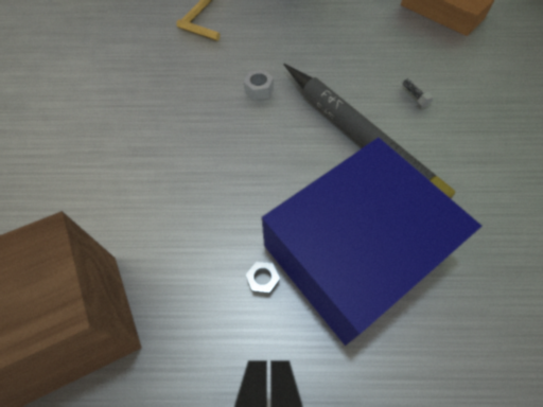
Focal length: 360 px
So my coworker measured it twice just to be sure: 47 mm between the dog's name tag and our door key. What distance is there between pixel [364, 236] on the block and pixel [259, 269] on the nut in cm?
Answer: The distance is about 5 centimetres.
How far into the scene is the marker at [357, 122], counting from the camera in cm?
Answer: I'd say 19.3 centimetres.
